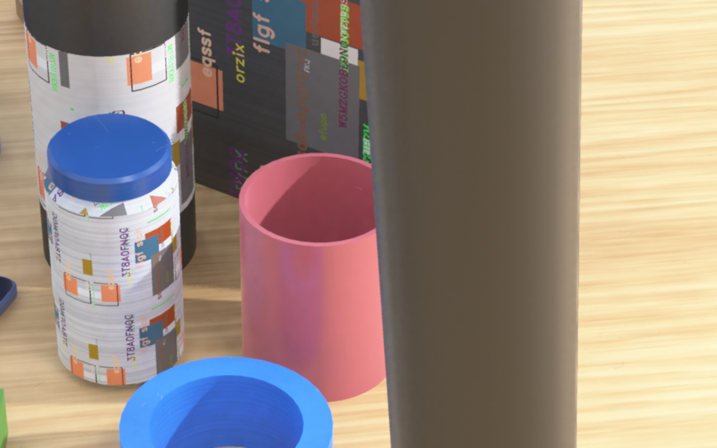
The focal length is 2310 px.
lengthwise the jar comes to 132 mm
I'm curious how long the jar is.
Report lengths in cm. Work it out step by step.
Real size = 13.2 cm (your figure)
Answer: 13.2 cm
